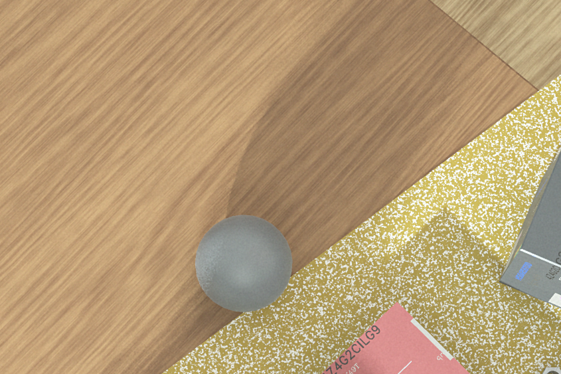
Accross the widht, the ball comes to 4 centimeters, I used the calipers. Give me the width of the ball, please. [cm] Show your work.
Real size = 4.0 cm (your figure)
So the width is 4.0 cm.
